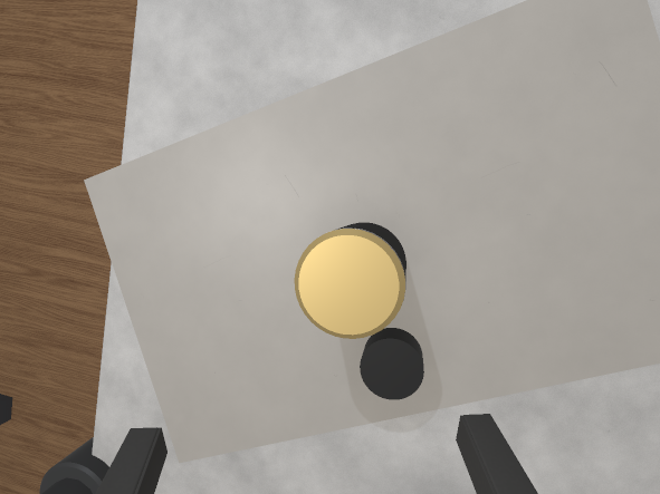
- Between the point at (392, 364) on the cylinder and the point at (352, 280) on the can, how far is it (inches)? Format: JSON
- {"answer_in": 4.6}
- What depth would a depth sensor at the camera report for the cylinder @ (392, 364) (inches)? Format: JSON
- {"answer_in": 13.9}
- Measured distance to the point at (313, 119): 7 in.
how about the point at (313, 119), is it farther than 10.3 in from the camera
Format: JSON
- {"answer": false}
